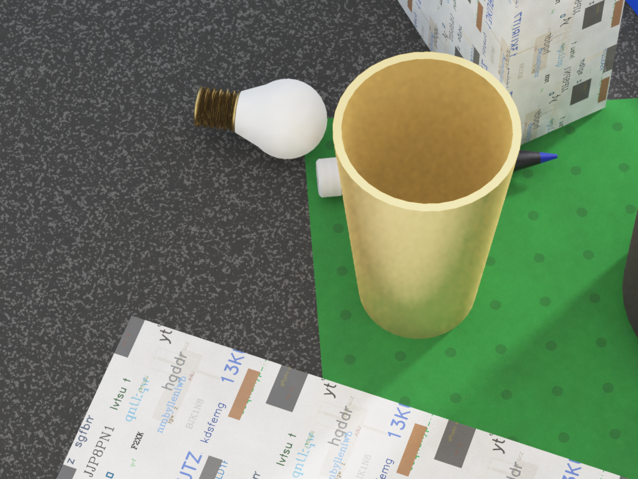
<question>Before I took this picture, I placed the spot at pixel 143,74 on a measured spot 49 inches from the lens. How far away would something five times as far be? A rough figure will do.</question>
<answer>Going by the figure you gave, it's 245 inches.</answer>
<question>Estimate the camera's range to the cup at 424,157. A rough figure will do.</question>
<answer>Measured from the camera, the cup at 424,157 is 45 inches away.</answer>
